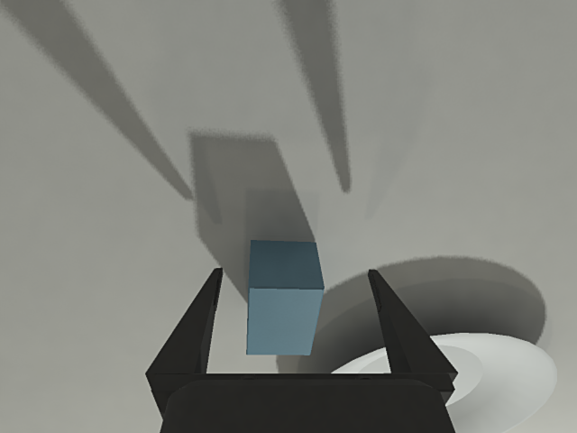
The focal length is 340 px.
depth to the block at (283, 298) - 149 mm
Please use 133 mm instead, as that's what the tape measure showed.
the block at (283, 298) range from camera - 133 mm
